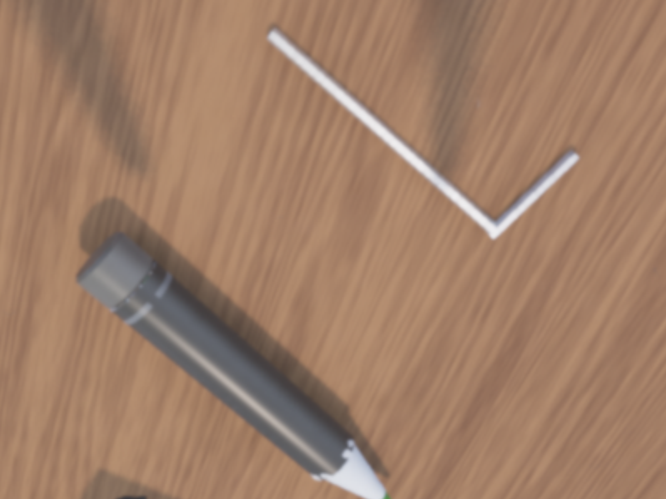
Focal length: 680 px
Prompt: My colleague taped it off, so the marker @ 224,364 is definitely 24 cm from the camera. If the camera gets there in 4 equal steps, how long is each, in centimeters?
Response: 6 cm

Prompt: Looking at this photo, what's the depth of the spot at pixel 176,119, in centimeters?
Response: 22.6 cm

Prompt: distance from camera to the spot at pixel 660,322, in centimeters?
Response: 27.3 cm

